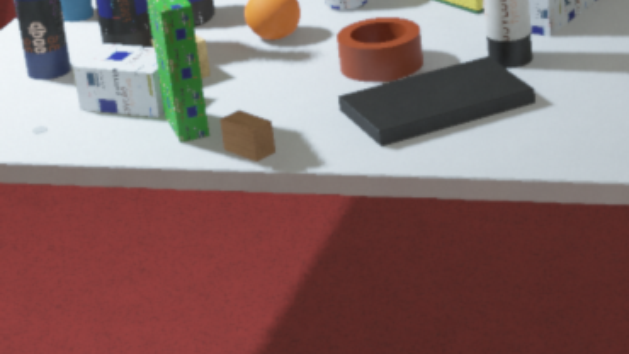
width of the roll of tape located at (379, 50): 0.11 metres
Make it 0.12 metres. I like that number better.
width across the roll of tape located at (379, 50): 0.11 metres
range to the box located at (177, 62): 2.16 metres
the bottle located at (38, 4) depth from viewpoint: 2.38 metres
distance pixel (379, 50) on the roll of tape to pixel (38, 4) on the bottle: 0.47 metres
